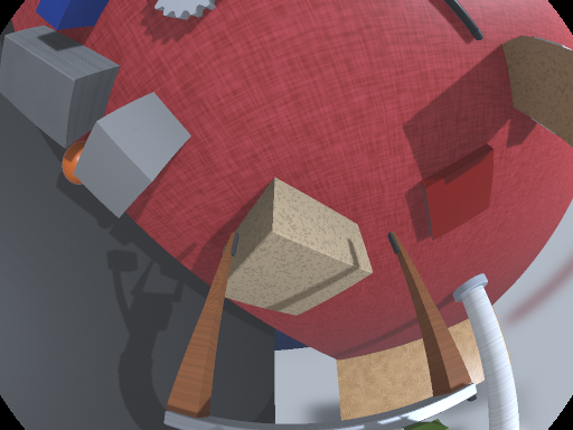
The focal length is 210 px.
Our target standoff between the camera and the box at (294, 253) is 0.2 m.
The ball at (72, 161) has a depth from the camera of 0.09 m.
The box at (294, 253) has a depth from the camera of 0.12 m.
